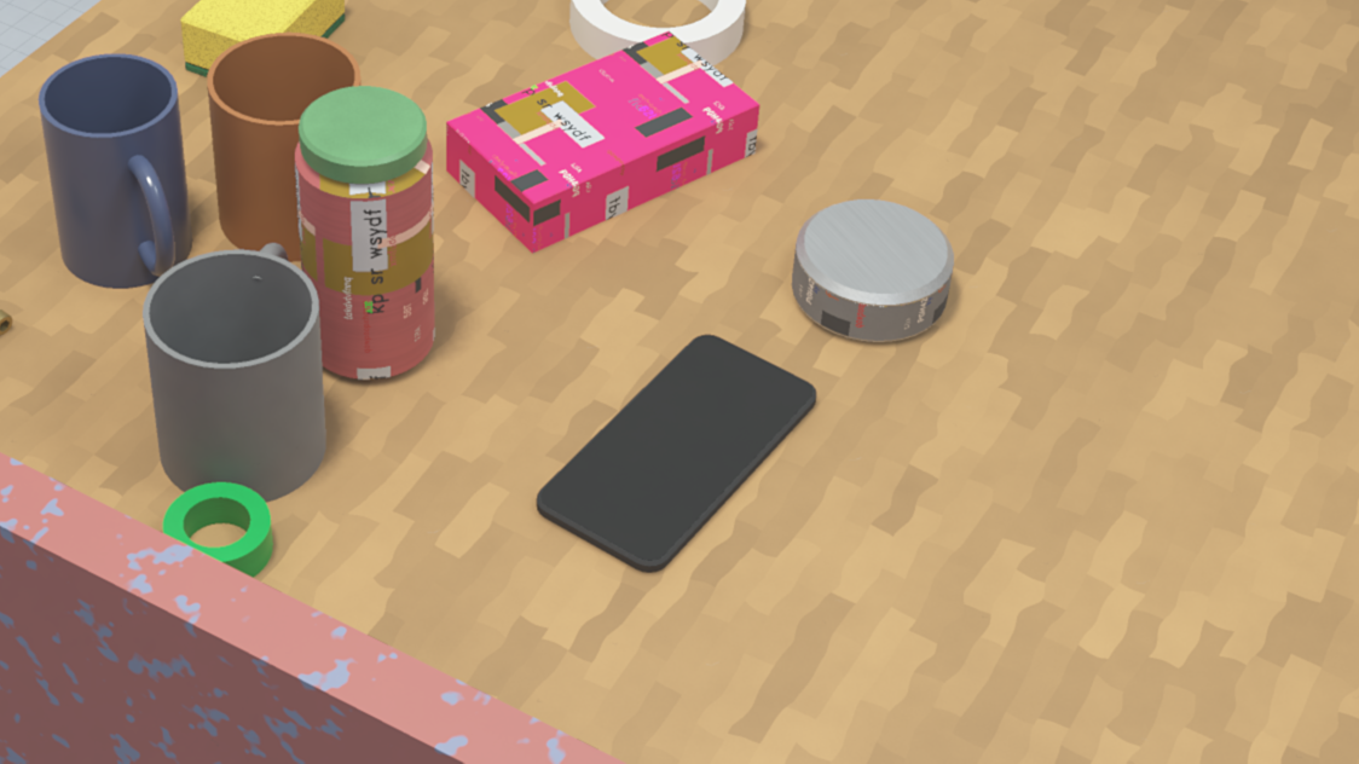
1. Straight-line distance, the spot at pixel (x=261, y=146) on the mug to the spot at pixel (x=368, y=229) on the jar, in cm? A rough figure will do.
12 cm
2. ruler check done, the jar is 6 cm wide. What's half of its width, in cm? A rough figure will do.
3 cm
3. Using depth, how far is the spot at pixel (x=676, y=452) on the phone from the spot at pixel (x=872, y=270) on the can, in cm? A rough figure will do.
14 cm
